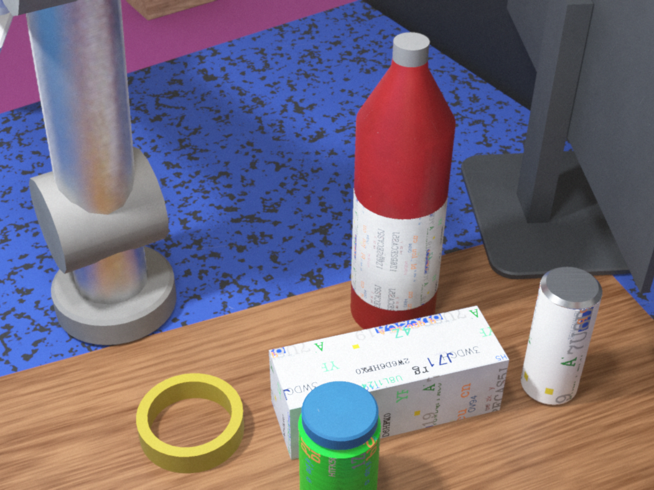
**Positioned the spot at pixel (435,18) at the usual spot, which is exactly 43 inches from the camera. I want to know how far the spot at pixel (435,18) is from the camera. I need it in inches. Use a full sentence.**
The camera is separated from the spot at pixel (435,18) by 43 inches.

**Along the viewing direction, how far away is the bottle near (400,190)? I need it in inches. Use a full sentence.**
The z-distance from the camera to the bottle near (400,190) is 26.1 inches.

